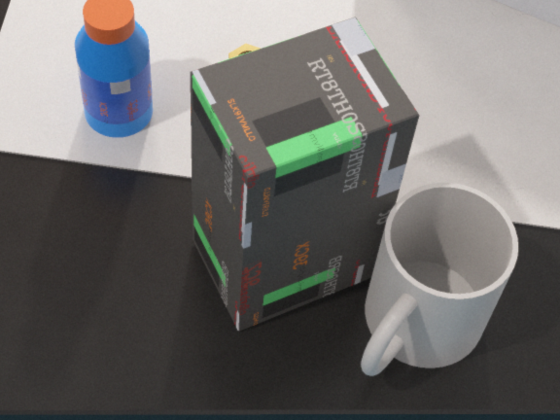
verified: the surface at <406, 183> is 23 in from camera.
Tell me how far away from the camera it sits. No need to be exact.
The answer is 23 in.
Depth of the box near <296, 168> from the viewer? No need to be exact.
Depth: 17 in.
